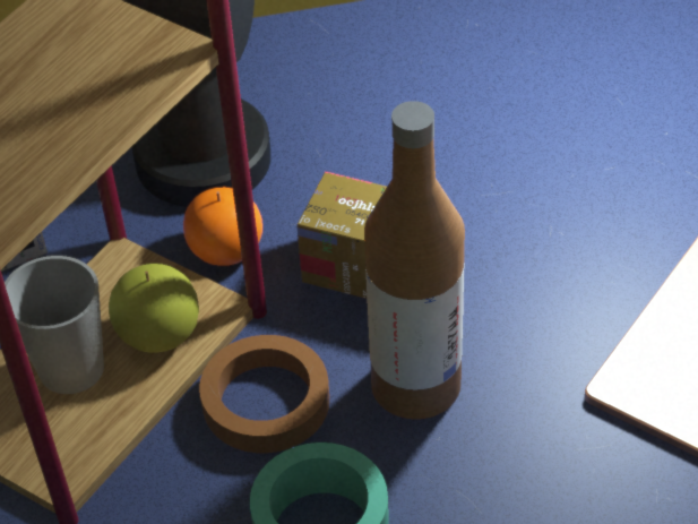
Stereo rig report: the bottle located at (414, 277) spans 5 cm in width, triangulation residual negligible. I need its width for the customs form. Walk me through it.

Actual span: about 5.0 cm, as given
So the width is 5.0 cm.
